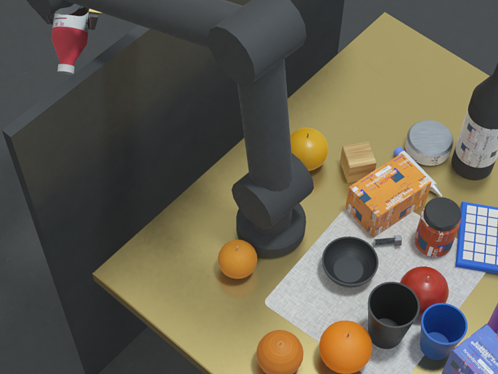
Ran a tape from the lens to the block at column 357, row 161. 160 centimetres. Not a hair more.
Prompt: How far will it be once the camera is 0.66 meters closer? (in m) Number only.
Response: 0.94

